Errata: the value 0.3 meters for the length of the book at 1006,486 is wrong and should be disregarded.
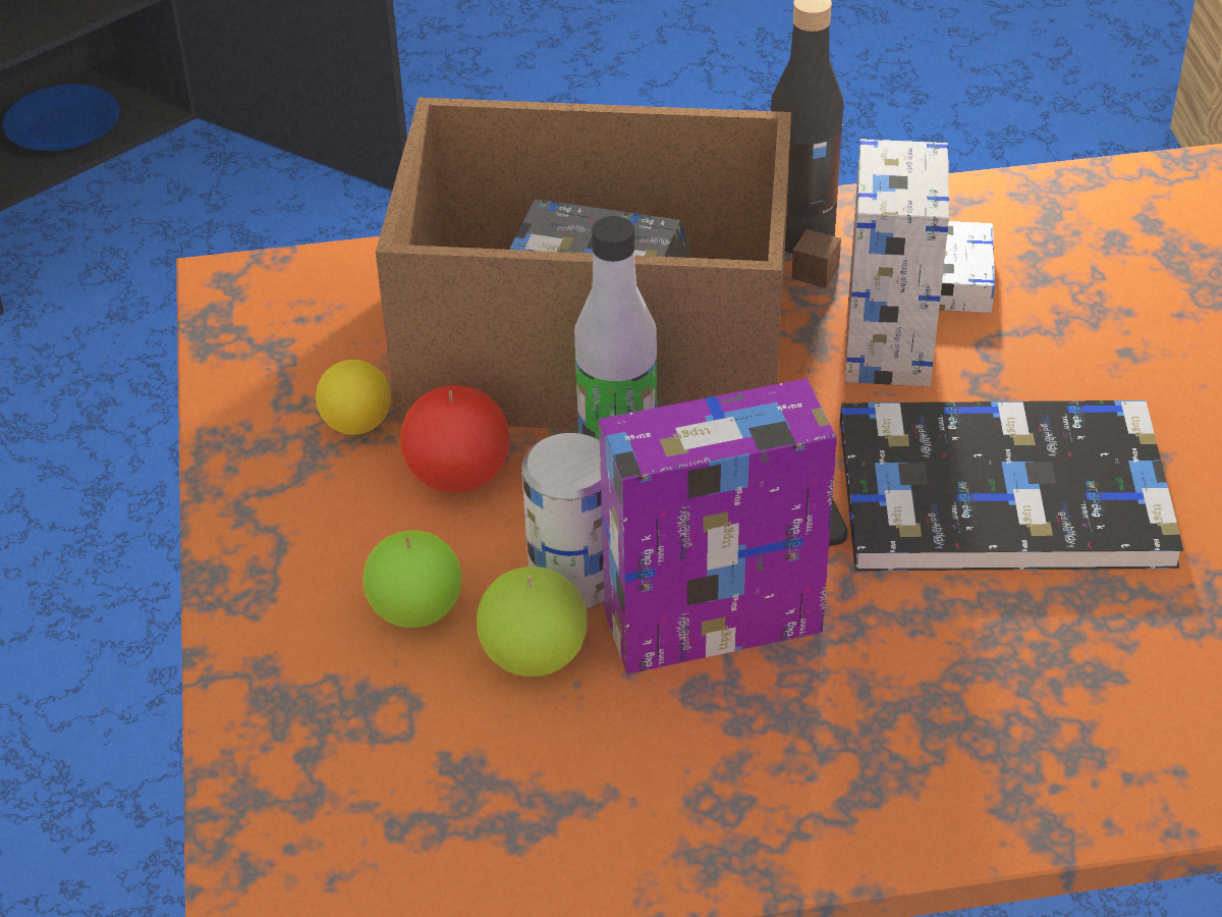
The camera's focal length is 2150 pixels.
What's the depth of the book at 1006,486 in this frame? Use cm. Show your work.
True size: about 23.9 cm
Endpoints: (846, 487), (1166, 484)
Size in the image = sqrt((1166 - 846)^2 + (487 - 484)^2) = 320 px
Depth = focal length * true size / size in the image = 2150 * 23.9 / 320 = 160.6 cm
